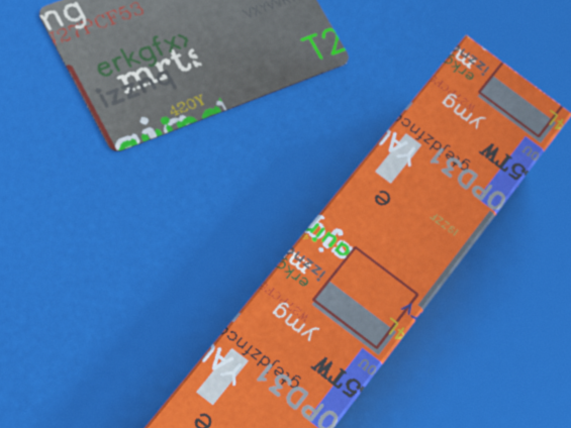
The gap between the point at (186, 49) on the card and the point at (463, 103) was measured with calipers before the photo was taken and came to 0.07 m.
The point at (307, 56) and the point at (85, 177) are 0.06 m apart.
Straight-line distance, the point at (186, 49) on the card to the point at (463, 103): 0.07 m.
